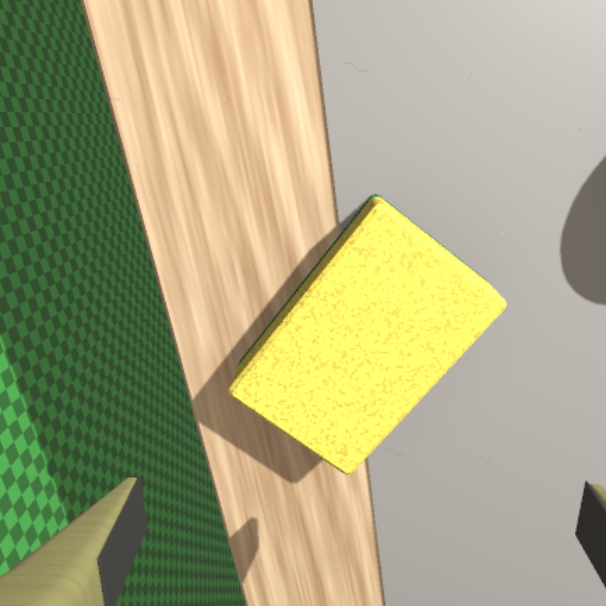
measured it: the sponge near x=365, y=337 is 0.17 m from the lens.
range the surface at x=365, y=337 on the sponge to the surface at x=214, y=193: 0.07 m
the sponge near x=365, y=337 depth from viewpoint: 0.17 m
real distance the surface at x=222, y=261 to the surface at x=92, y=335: 0.4 m
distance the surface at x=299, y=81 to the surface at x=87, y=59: 0.56 m
